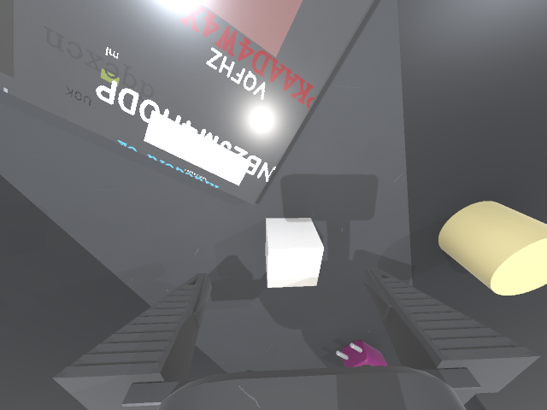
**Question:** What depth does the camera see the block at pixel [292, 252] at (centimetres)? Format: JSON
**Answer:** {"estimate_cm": 11.6}

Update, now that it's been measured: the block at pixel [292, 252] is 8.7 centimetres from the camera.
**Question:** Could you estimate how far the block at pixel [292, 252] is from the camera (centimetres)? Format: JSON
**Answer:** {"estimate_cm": 8.7}

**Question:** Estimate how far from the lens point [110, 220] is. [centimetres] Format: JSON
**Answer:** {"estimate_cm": 10}

